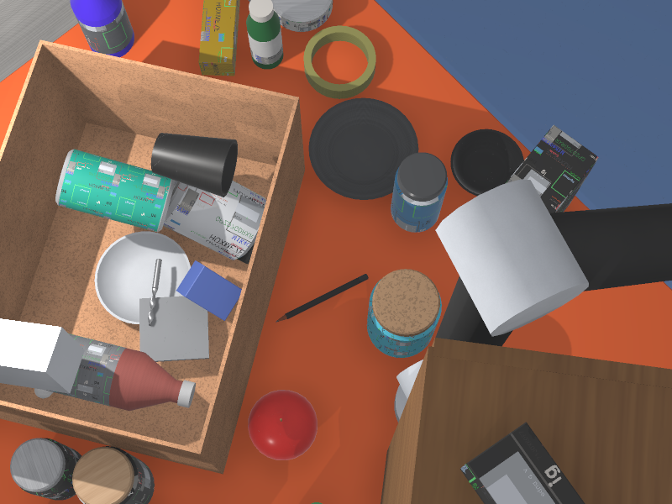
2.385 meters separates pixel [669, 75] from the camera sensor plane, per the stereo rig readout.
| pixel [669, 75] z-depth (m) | 2.385 |
